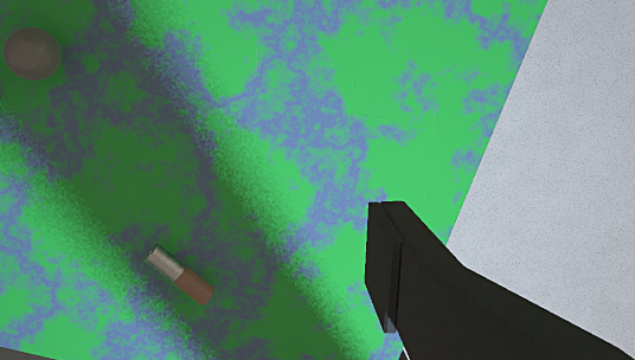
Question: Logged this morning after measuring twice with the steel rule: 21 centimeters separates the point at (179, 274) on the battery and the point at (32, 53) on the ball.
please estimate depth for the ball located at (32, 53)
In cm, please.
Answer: 35.3 cm

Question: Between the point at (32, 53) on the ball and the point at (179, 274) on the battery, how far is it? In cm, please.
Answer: 21 cm

